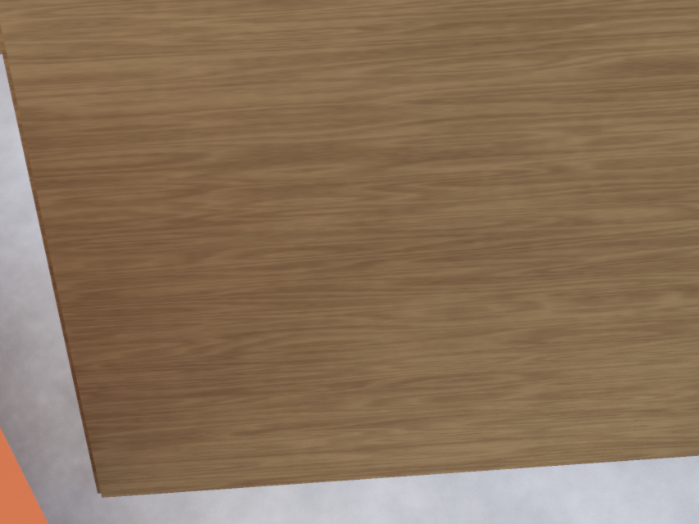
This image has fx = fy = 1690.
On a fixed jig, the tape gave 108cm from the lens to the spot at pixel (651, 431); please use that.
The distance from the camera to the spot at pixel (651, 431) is 108cm.
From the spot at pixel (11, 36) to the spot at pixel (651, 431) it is 51cm.
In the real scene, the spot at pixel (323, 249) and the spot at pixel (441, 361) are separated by 13cm, point to point.
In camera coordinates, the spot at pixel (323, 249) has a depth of 91cm.
